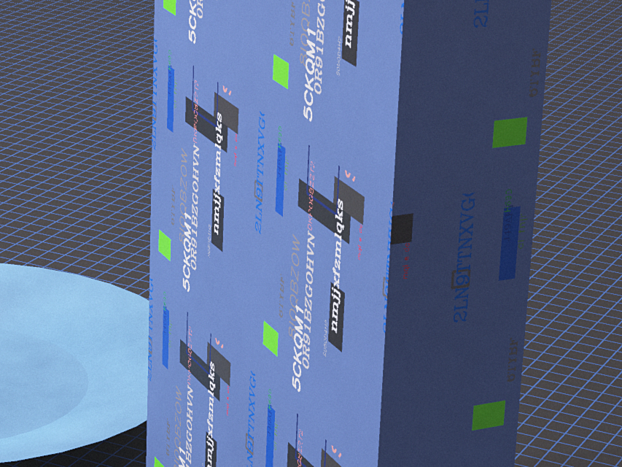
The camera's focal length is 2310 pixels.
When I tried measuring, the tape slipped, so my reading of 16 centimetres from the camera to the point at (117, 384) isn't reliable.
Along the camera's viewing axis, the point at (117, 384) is 107.2 centimetres out.
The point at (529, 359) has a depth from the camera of 114.2 centimetres.
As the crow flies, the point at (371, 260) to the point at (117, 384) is 34.6 centimetres.
